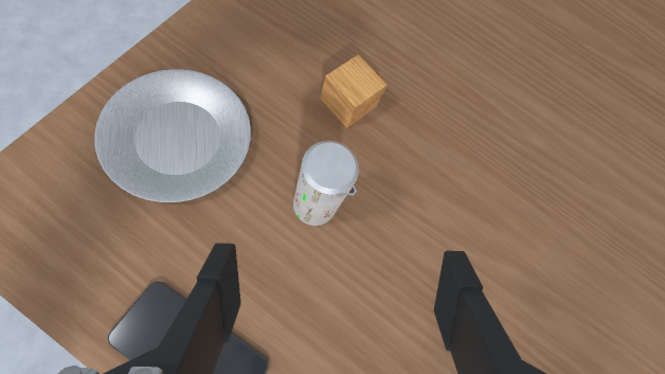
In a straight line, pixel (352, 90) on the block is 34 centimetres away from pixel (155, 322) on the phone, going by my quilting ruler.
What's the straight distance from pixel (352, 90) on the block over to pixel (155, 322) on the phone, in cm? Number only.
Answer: 34
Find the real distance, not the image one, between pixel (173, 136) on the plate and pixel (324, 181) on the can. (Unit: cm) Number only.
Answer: 23.4
